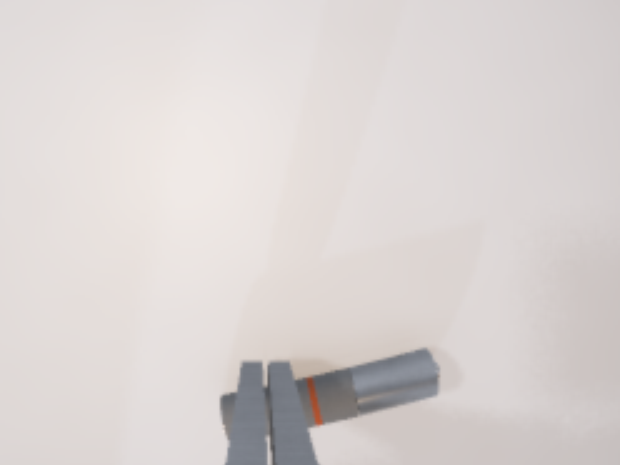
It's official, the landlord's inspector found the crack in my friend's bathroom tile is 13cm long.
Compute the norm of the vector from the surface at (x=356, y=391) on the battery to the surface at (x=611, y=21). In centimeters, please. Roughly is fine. 9cm
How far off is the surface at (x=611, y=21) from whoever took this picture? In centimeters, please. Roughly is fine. 10cm
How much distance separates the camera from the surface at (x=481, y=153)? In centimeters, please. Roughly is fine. 10cm
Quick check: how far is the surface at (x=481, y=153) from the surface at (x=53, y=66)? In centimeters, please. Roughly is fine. 8cm
